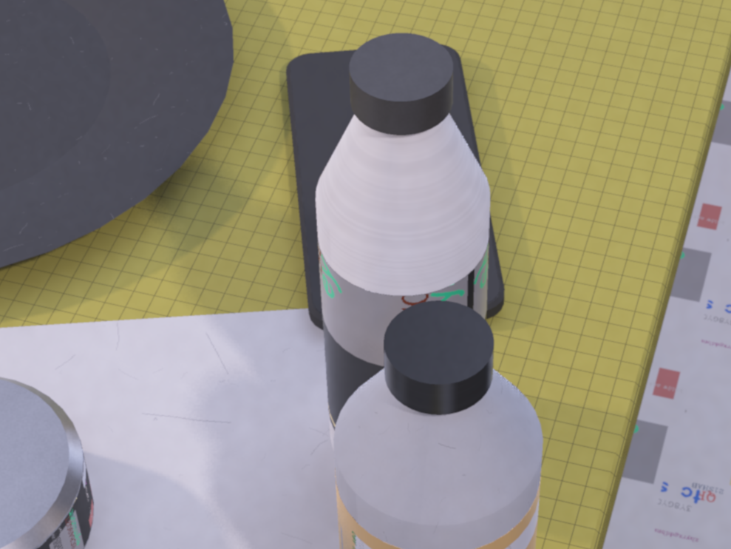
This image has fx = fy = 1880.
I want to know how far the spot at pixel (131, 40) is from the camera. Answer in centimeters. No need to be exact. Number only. 80
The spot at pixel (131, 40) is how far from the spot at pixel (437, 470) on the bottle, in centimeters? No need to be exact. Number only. 35
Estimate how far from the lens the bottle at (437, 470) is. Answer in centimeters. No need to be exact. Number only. 52
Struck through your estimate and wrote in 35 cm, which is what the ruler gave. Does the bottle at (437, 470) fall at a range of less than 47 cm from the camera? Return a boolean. True
